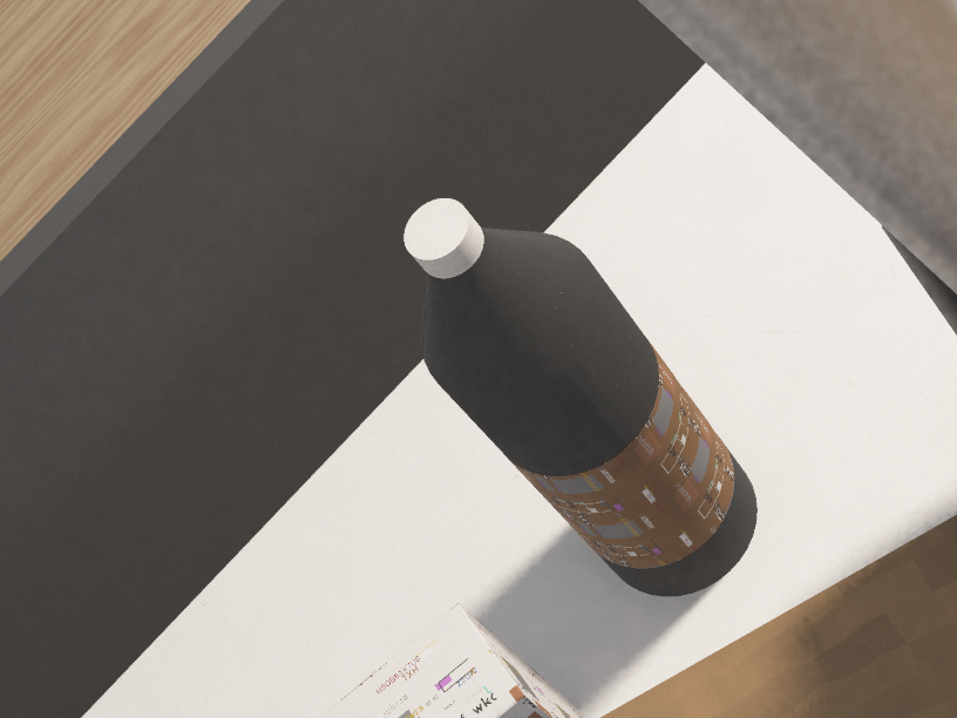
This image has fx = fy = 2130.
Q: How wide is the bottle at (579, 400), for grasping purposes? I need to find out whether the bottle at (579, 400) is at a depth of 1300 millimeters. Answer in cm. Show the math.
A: Distance from the camera: about 98.4 cm
Edges: (497, 446), (645, 337)
Size in pixels = sqrt((645 - 497)^2 + (446 - 337)^2) = 184 px
True size = distance from the camera * size in pixels / focal length = 98.4 * 184 / 2130 = 8.5 cm
